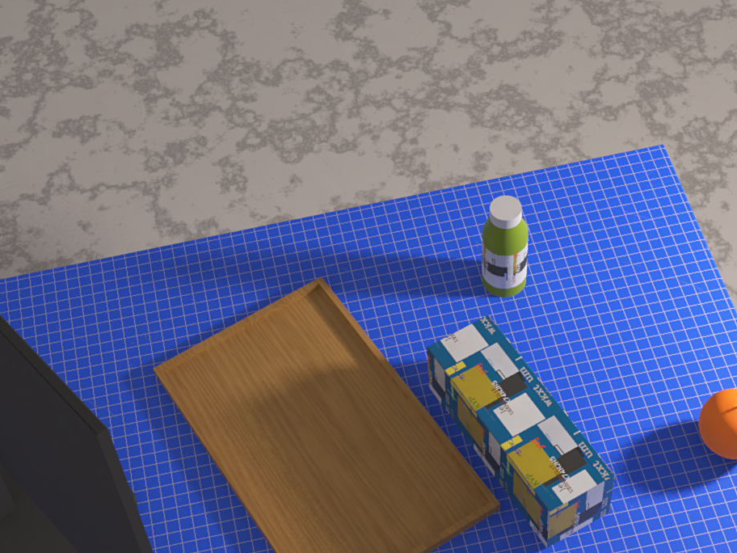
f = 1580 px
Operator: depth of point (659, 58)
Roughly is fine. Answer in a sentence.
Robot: The z-distance from the camera to point (659, 58) is 265 cm.
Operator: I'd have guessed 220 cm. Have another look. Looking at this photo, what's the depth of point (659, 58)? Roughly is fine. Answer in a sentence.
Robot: The camera sees point (659, 58) at a depth of 265 cm.
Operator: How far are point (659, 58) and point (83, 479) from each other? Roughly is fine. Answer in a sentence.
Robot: A straight line from point (659, 58) to point (83, 479) would be 178 cm long.
